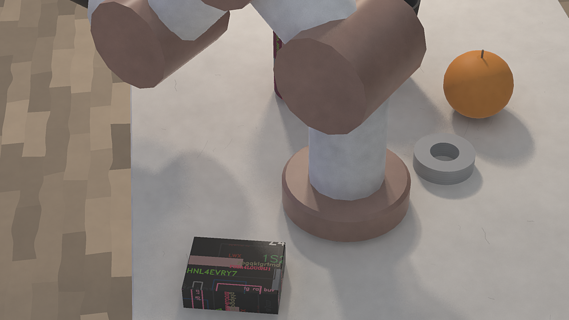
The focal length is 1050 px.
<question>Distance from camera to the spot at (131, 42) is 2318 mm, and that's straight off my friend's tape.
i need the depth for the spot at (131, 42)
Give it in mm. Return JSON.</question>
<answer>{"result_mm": 2318}</answer>
